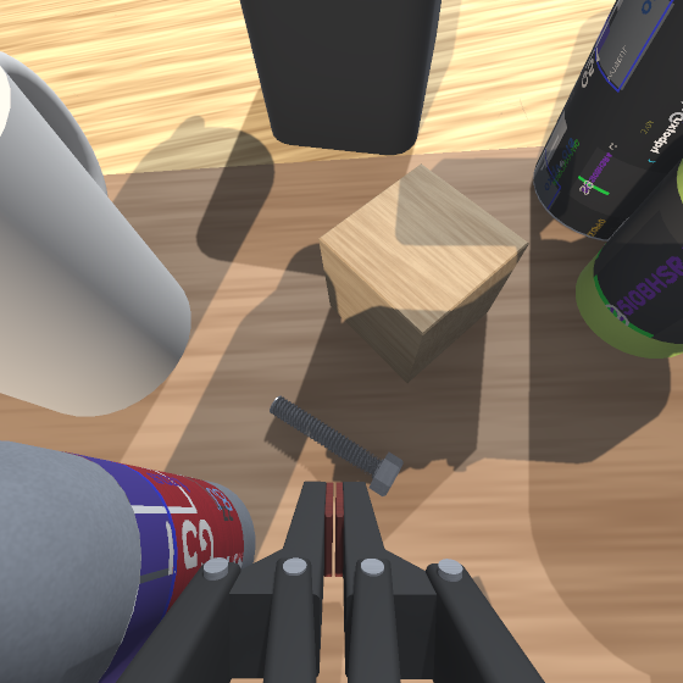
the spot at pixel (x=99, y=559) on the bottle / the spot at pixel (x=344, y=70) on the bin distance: 19.3 cm
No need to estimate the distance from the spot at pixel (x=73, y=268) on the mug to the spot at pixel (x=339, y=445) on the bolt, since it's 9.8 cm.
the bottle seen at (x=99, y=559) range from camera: 5.9 cm
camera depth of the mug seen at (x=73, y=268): 10.7 cm
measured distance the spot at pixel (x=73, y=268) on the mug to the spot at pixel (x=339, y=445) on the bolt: 9.8 cm
